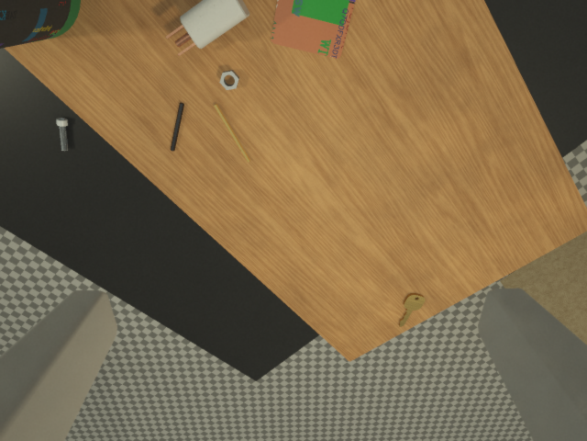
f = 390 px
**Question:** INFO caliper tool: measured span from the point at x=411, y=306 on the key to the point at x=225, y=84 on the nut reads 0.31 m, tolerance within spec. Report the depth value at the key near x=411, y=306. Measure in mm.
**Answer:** The depth is 450 mm.

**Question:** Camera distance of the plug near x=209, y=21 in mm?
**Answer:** The depth is 270 mm.

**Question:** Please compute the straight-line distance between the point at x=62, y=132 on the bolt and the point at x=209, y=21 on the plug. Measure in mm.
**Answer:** 168 mm

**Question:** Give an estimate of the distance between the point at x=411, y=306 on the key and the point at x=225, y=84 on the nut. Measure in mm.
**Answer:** Straight line: 310 mm.

